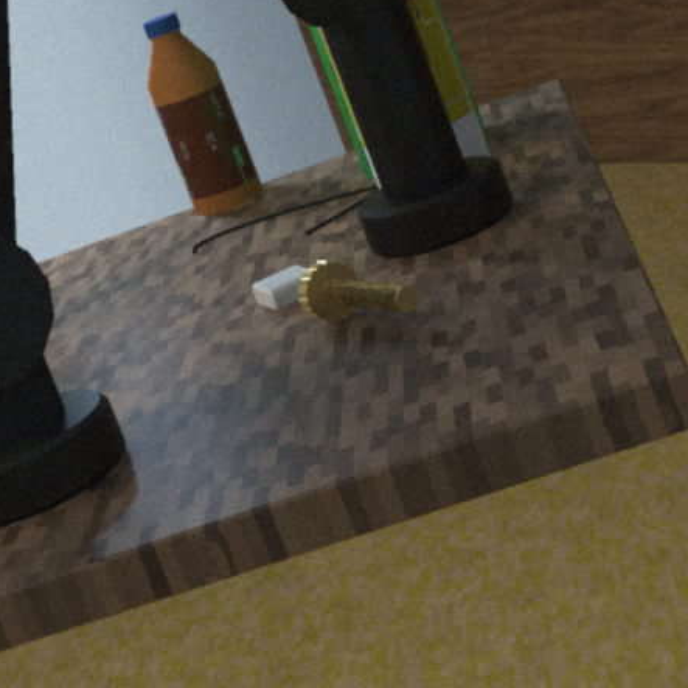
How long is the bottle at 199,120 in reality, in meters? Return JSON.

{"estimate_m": 0.17}

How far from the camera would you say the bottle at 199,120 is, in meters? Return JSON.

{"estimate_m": 1.78}

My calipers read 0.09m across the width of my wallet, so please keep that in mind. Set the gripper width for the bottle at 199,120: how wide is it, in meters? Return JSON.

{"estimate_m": 0.06}

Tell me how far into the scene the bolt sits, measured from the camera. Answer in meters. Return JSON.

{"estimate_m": 1.28}

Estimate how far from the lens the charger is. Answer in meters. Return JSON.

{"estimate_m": 1.39}

